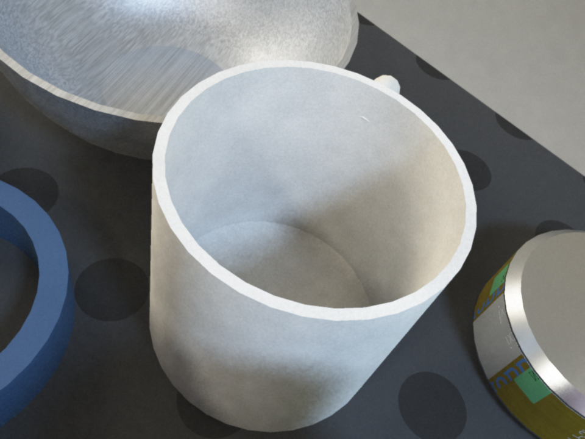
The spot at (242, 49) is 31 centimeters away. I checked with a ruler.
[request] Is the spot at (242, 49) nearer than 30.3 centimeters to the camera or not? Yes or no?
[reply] No.
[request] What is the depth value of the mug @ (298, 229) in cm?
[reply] Approx. 25.6 centimeters.
